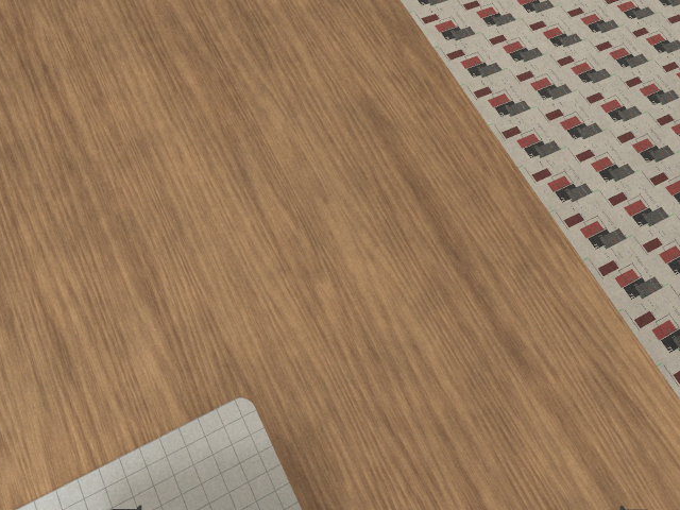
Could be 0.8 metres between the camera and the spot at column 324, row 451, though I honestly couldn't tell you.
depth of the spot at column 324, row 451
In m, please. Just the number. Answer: 0.482
